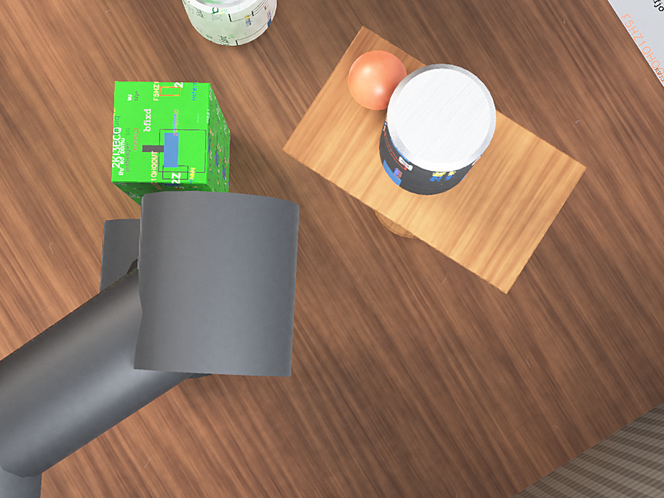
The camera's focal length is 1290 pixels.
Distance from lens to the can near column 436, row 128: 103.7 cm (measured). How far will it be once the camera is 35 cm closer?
68.7 cm
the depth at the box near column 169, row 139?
121.3 cm
